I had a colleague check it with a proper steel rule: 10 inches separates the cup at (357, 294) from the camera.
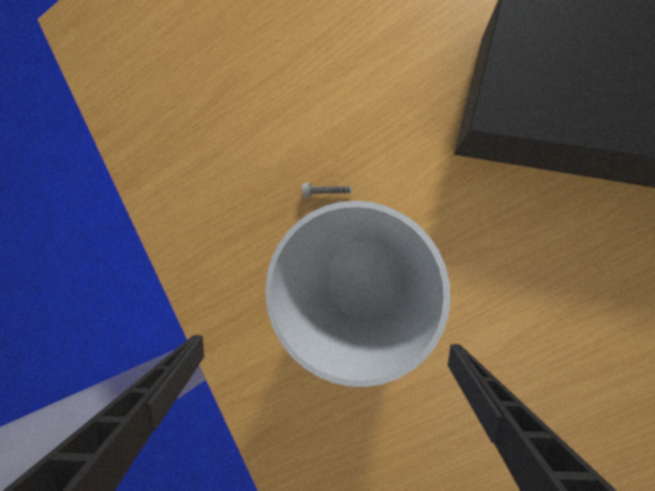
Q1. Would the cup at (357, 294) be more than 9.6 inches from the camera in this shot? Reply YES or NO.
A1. YES

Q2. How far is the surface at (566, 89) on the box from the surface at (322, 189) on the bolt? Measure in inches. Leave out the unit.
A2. 6.8

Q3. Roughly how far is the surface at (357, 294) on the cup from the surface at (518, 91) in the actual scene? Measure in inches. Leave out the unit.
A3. 7

